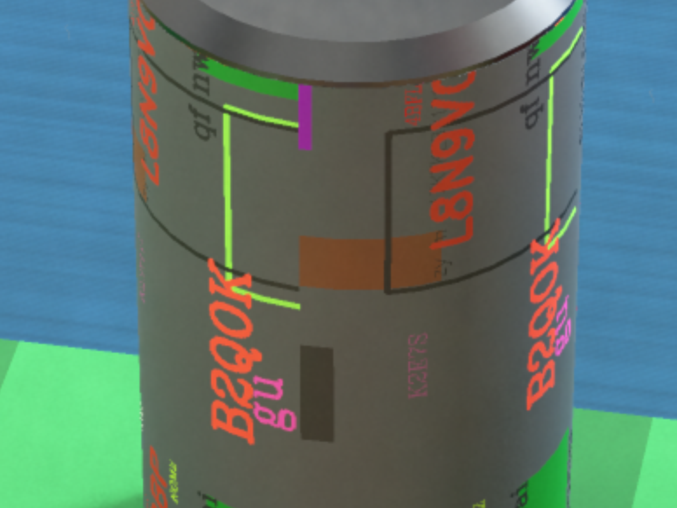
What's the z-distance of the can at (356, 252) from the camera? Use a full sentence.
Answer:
The depth of the can at (356, 252) is 72.6 centimetres.
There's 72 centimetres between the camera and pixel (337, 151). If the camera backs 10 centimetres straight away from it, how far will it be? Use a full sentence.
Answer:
That would be 82 centimetres.
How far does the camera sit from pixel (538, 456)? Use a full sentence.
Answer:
Measured from the camera, pixel (538, 456) is 77.1 centimetres away.
